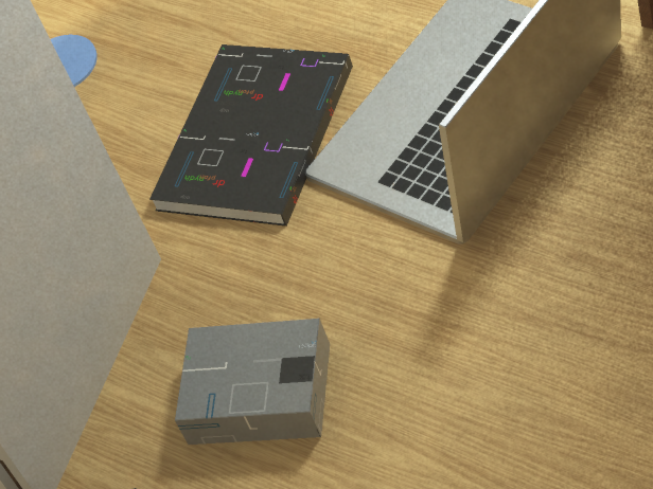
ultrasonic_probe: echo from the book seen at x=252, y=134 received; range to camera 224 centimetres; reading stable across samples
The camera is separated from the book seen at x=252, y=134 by 224 centimetres.
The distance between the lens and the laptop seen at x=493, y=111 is 199 centimetres.
